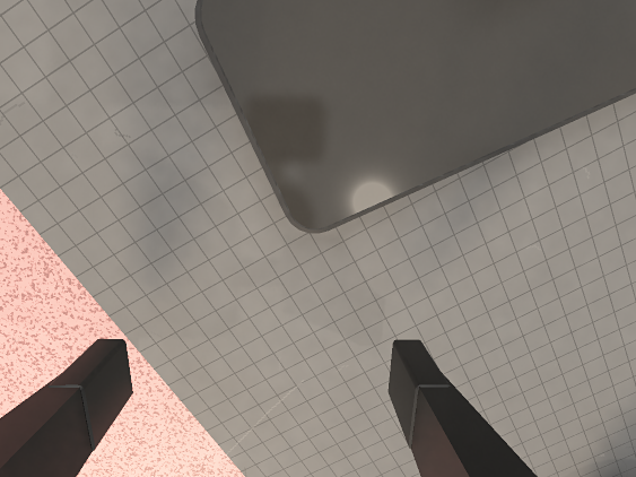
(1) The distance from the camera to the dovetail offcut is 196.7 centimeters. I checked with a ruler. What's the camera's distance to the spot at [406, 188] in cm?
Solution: ~10.4 centimeters
